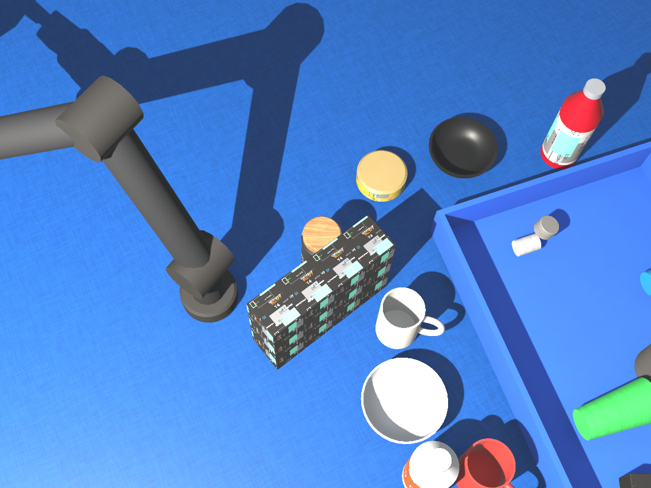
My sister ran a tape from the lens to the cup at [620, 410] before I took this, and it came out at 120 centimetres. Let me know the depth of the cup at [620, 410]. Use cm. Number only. 120
